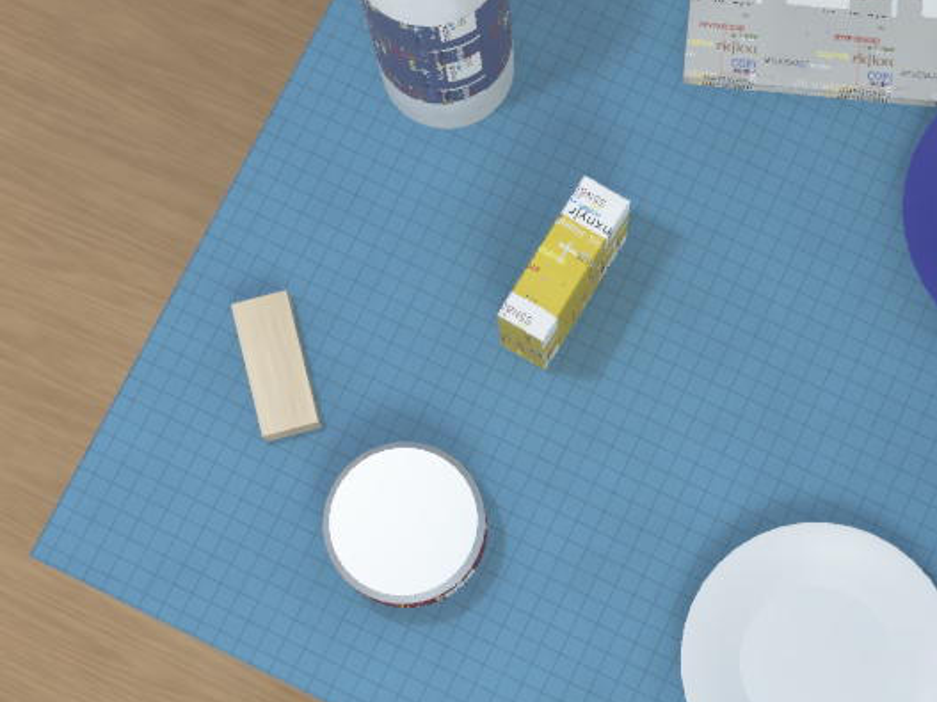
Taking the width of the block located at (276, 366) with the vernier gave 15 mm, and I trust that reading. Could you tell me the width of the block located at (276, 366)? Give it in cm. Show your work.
Real size = 1.5 cm (your figure)
There's nothing to calculate: the width is 1.5 cm.
